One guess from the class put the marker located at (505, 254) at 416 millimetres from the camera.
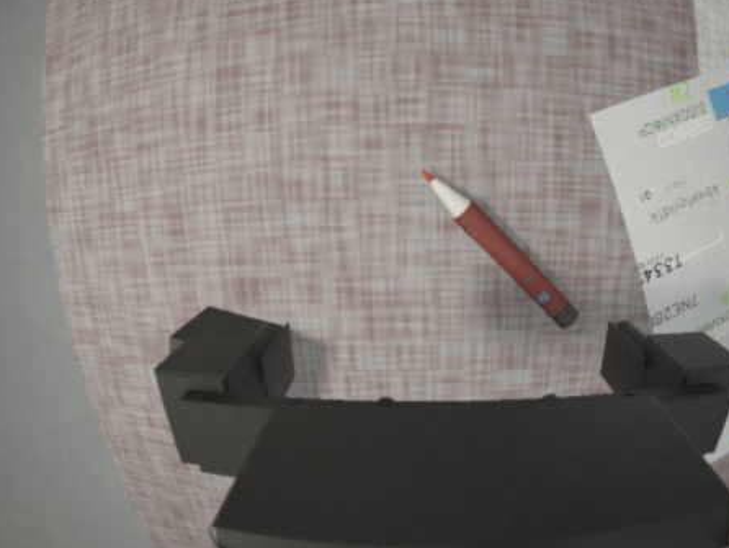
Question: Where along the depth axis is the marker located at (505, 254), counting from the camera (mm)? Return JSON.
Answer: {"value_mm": 219}

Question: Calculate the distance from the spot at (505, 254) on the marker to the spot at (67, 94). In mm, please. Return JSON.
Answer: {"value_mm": 307}

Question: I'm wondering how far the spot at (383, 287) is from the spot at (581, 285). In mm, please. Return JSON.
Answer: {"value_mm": 117}

